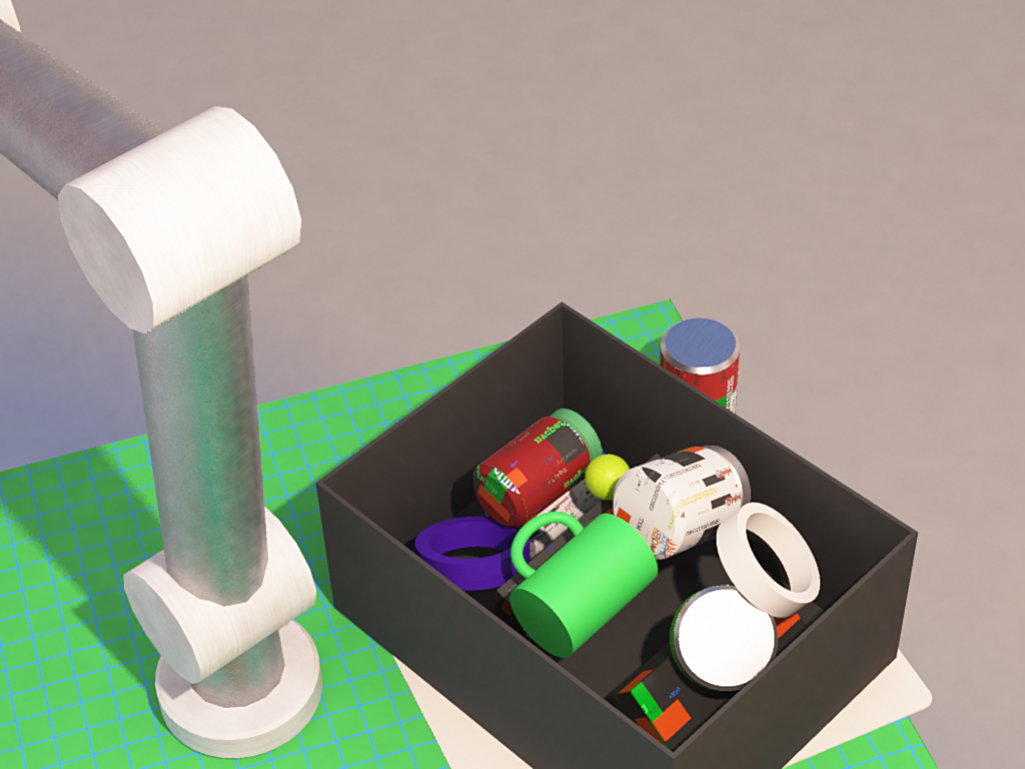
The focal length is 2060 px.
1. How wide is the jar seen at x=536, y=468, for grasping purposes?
0.2 feet
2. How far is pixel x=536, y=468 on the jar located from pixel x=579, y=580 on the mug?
0.5 feet
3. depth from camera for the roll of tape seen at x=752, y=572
5.4 feet
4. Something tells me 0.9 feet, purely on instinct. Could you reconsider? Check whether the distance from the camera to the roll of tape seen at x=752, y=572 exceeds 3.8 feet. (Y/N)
Y
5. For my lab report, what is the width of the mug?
0.4 feet
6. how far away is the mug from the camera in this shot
5.5 feet
